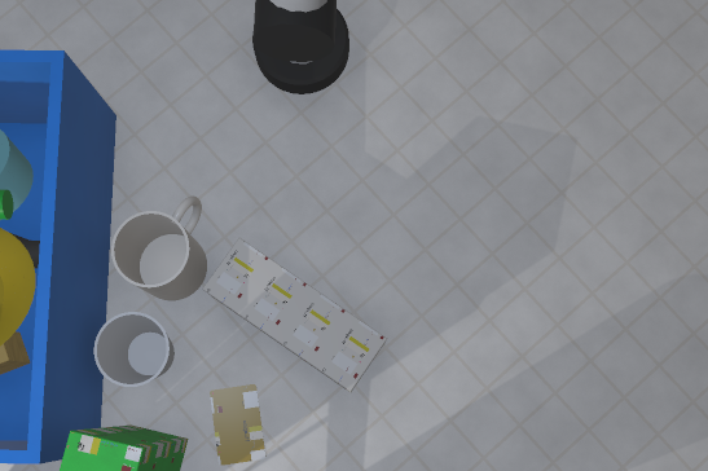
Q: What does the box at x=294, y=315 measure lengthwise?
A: 7.7 inches.
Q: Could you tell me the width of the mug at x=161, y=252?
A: 3.7 inches.
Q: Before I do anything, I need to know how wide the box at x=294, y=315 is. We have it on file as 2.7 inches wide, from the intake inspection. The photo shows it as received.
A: 2.7 inches.
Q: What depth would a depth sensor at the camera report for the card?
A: 34.2 inches.
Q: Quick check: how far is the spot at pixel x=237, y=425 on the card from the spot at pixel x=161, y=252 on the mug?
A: 8.6 inches.
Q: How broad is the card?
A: 2.1 inches.
